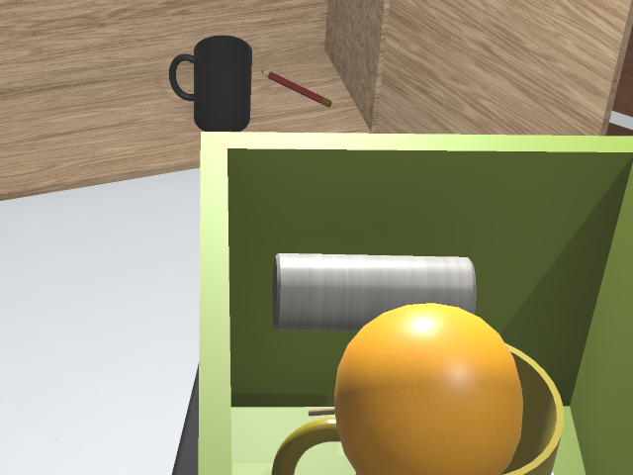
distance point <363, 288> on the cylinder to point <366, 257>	1.6 centimetres
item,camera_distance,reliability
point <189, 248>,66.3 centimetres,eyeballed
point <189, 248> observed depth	190.5 centimetres
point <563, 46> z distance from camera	173.4 centimetres
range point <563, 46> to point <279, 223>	113.6 centimetres
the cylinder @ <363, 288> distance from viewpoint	61.9 centimetres
